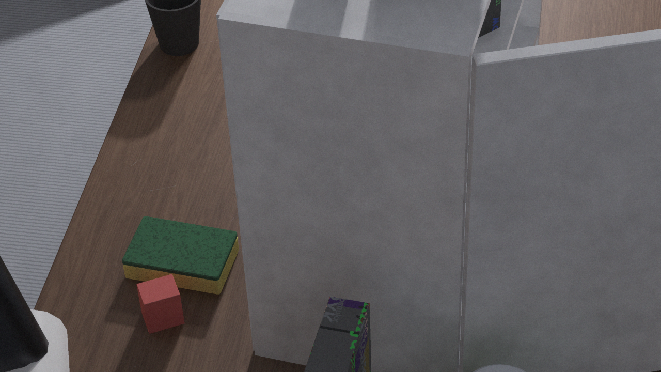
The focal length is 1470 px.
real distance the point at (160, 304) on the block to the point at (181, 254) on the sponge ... 80 mm
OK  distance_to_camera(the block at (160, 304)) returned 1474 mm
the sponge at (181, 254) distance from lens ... 1538 mm
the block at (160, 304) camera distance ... 1474 mm
